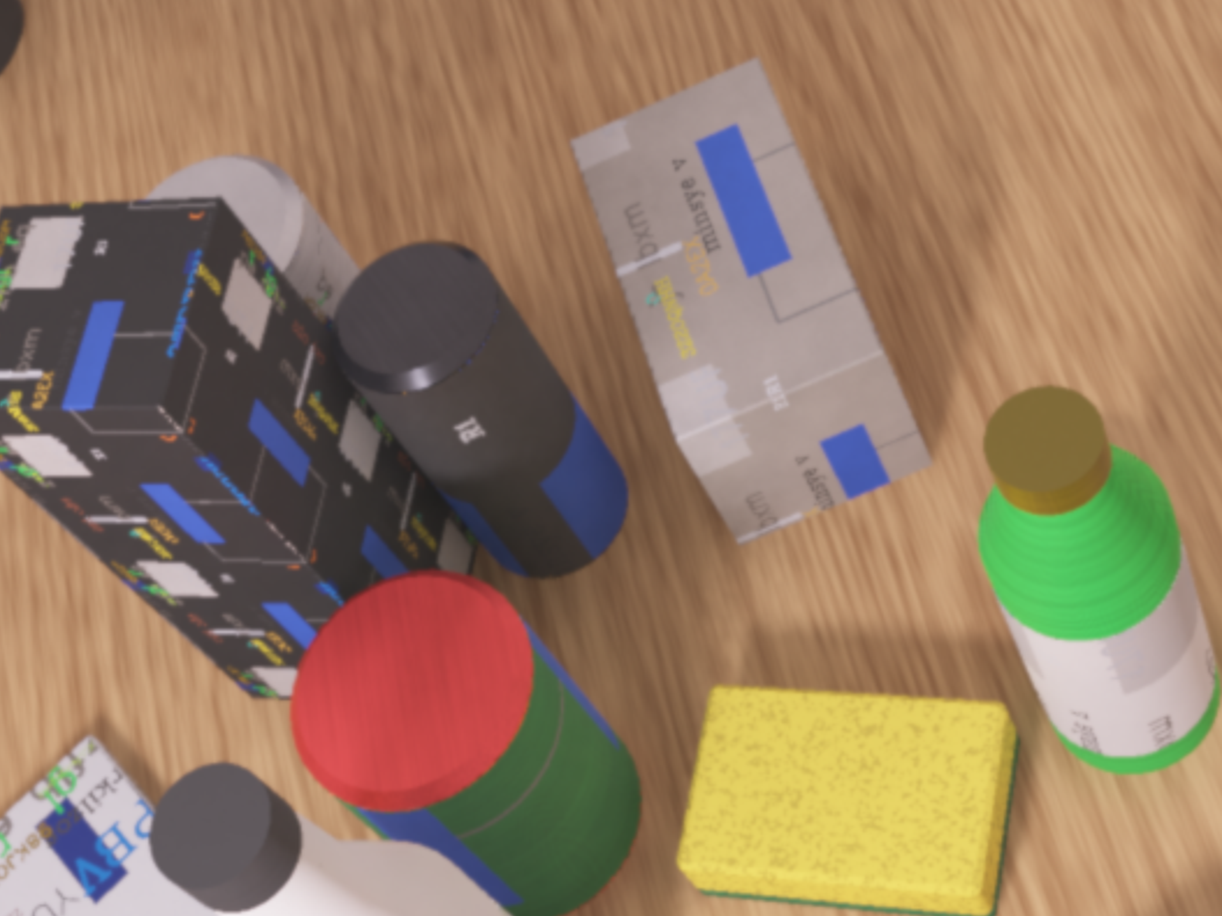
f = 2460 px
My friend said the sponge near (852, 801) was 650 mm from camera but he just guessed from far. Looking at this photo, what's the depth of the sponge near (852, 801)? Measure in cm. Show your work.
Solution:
Actual span ≈ 9.5 cm
Endpoints: (692, 783), (1010, 814)
Apparent span = √((1010 - 692)² + (814 - 783)²) = 320 px
Depth = focal length · actual span / apparent span = 2460 · 9.5 / 320 = 73.0 cm
